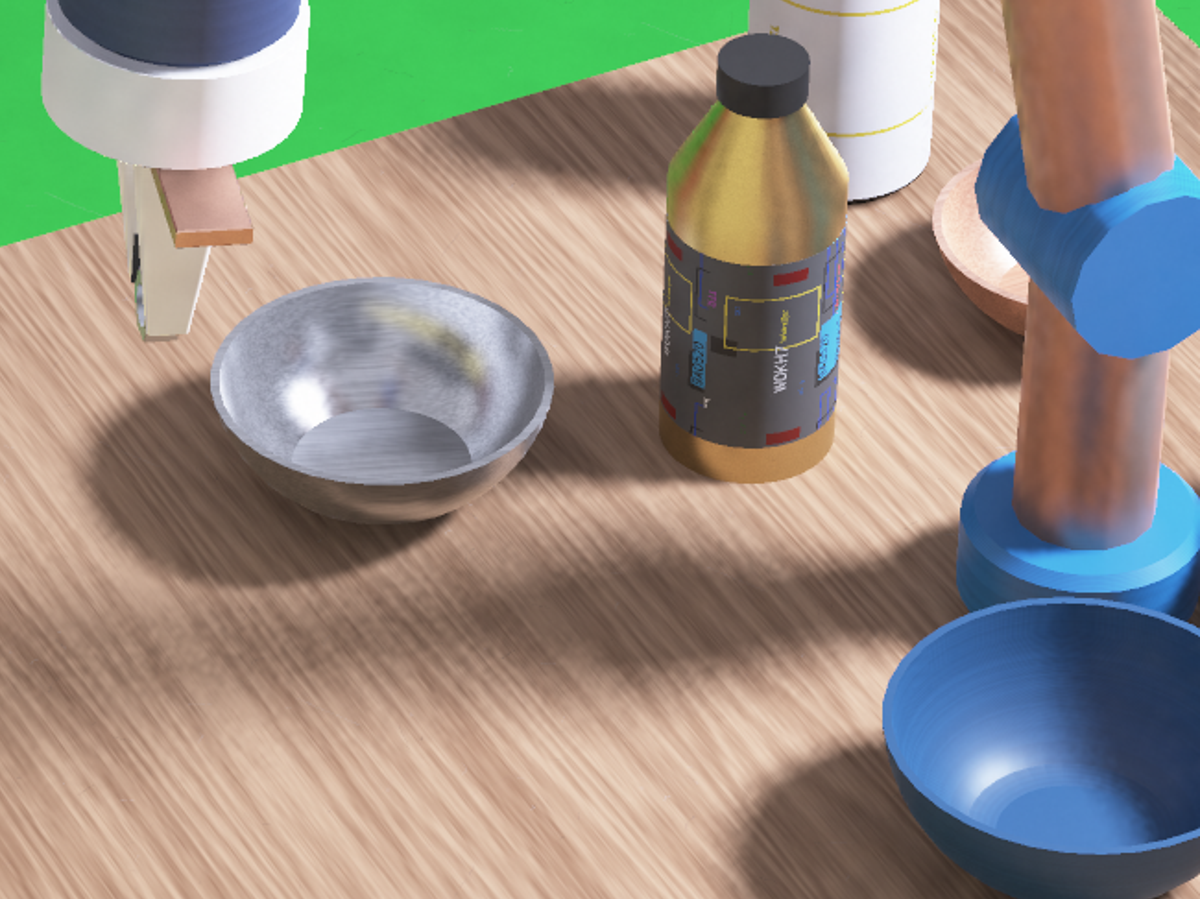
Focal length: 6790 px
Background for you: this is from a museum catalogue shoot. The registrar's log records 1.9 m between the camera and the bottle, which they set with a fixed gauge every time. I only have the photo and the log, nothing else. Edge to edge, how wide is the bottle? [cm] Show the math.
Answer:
Distance = 190.0 cm (your figure)
Endpoints: (666, 254), (843, 262)
Apparent size = sqrt((843 - 666)**2 + (262 - 254)**2) = 177 px
True size = distance * apparent size / focal length = 190.0 * 177 / 6790 = 5.0 cm
